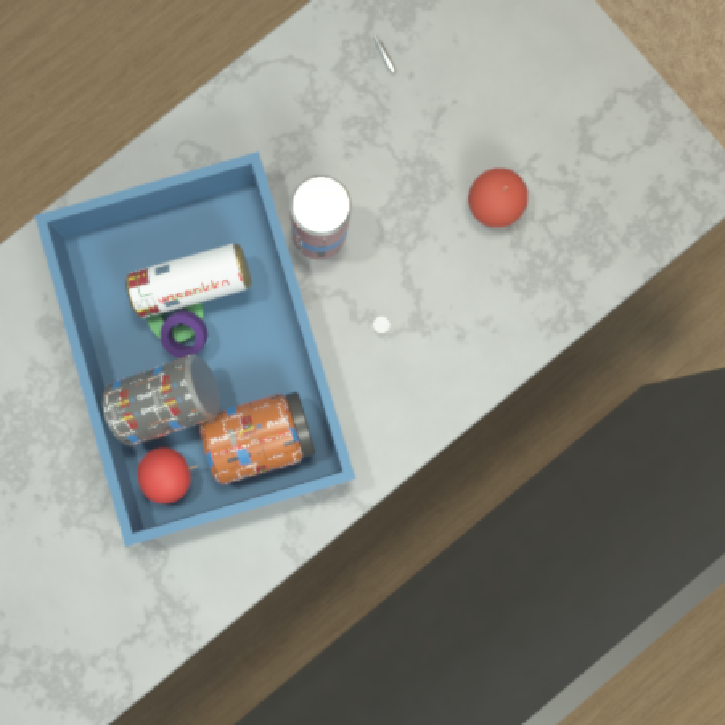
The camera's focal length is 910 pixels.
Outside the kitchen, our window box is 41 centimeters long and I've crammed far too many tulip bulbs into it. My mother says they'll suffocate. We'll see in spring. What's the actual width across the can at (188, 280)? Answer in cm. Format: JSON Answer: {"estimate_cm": 4.9}
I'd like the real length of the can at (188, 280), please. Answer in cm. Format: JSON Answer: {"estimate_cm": 13.6}
